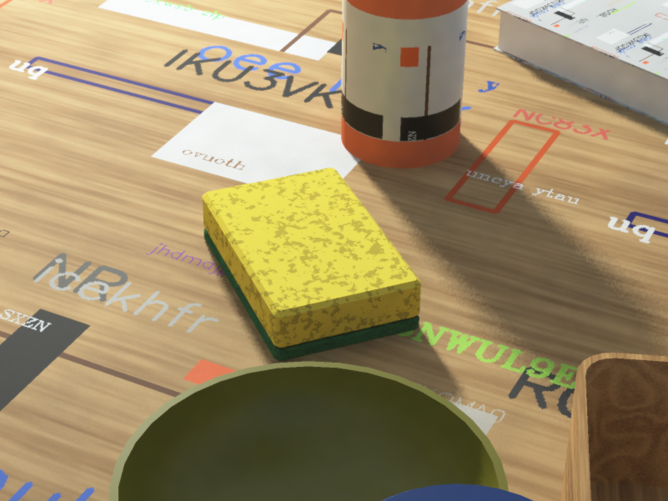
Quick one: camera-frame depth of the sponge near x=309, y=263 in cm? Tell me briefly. Roughly 65.2 centimeters.
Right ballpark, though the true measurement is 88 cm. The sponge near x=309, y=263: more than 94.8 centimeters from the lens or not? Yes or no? no
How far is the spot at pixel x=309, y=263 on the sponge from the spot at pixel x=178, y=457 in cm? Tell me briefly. It comes to 16.9 centimeters.
